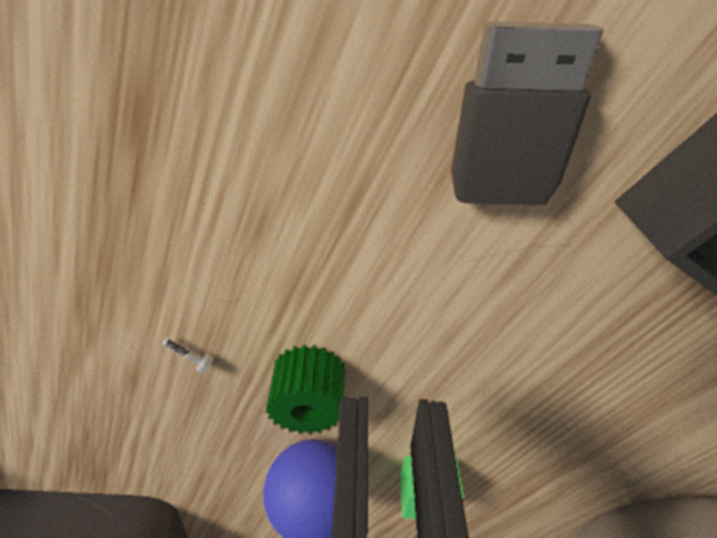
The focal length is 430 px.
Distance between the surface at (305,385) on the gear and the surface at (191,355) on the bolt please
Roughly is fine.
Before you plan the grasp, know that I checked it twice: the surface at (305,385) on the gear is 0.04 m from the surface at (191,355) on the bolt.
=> 0.04 m
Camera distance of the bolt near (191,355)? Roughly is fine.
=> 0.14 m
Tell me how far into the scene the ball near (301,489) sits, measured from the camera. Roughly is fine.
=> 0.15 m
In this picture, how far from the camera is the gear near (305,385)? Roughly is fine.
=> 0.13 m
